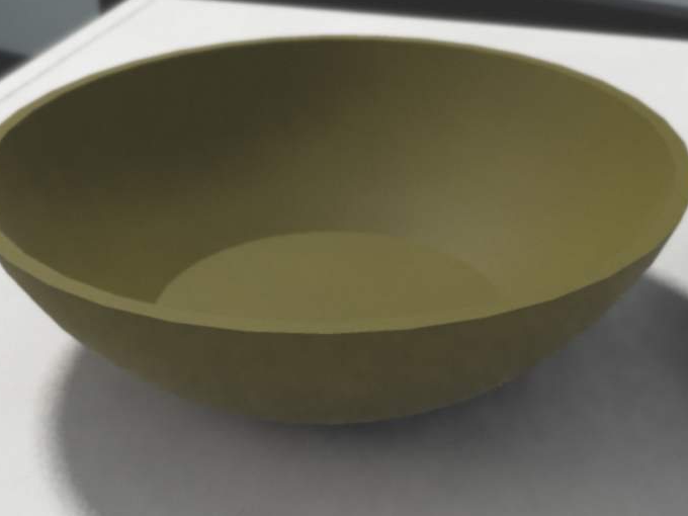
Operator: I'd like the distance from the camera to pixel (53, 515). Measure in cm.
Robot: Approx. 19.3cm
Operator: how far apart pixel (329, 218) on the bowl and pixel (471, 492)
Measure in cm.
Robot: Approx. 8.4cm
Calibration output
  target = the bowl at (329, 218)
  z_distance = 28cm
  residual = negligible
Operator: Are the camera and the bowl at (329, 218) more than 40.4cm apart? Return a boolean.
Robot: False
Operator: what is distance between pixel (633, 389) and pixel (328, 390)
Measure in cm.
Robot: Approx. 6.9cm
